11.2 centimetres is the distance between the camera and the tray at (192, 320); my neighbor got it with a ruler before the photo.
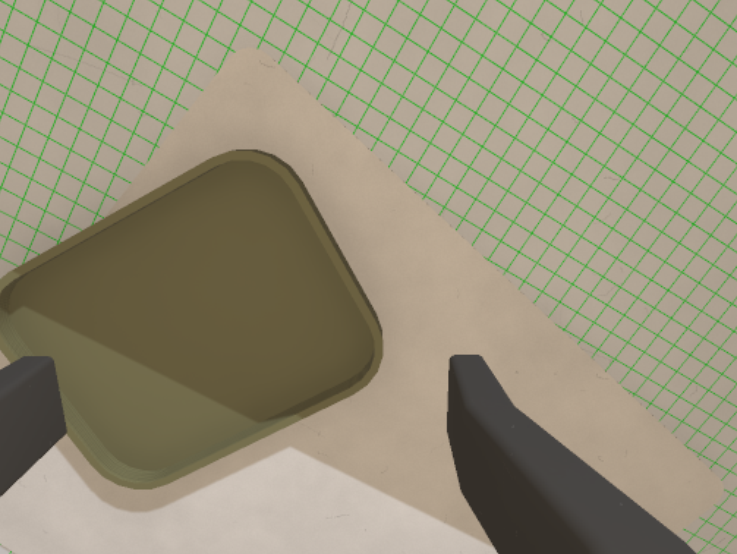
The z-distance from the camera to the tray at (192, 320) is 11.2 centimetres.
